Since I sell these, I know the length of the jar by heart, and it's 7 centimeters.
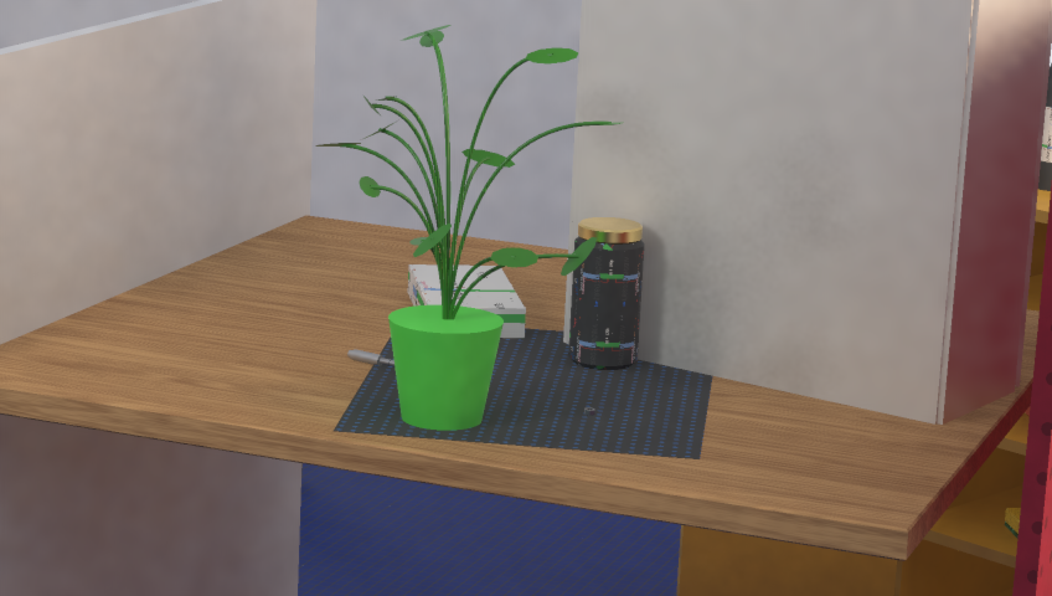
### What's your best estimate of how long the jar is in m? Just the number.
0.07

